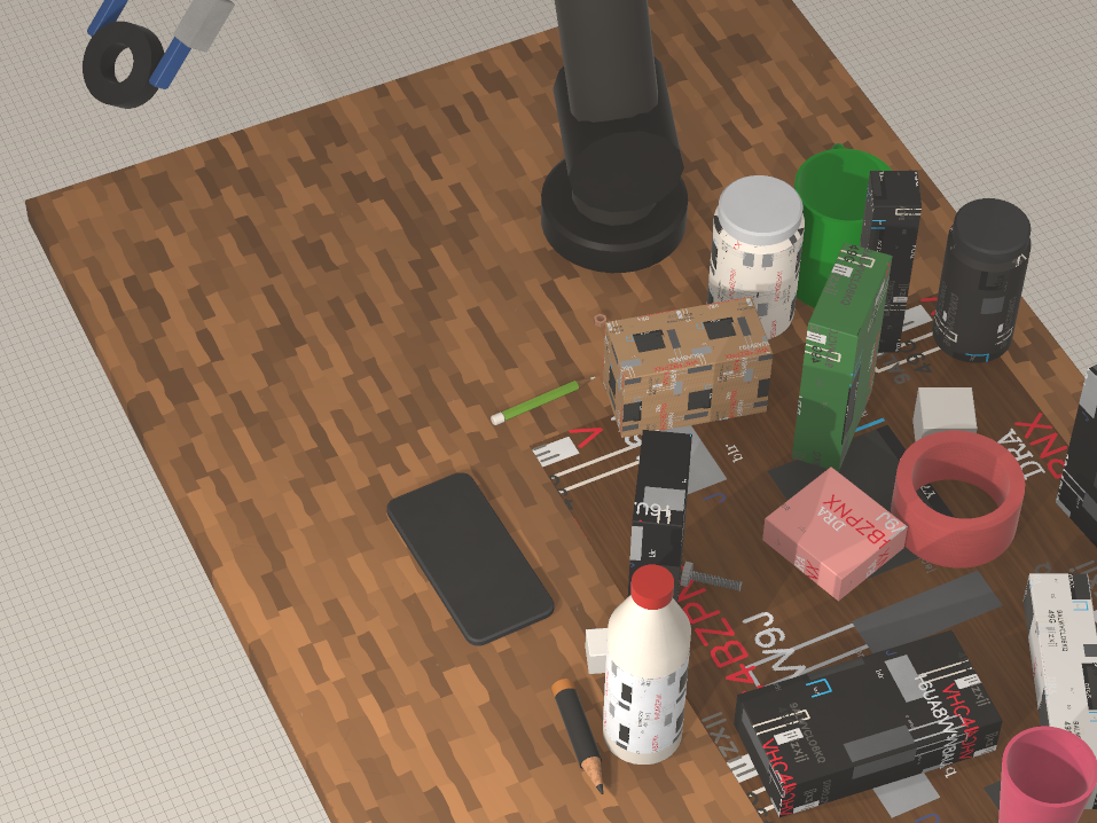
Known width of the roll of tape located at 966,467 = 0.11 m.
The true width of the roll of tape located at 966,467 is 0.11 m.
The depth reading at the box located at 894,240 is 2.68 m.
